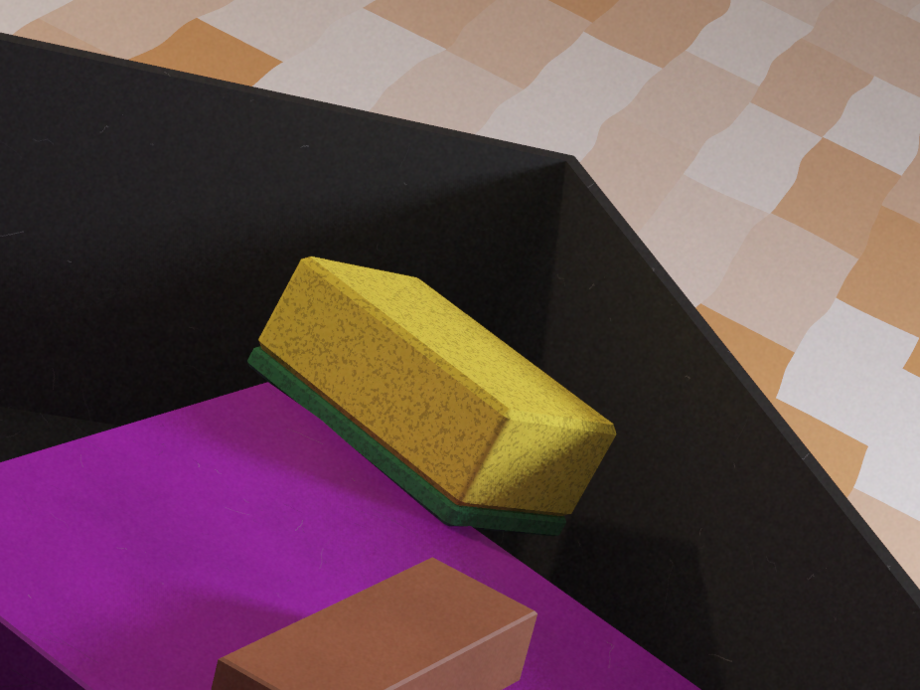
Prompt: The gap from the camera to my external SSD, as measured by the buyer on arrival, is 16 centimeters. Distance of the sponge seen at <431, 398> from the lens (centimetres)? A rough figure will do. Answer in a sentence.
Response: The sponge seen at <431, 398> sits about 84 centimeters away.

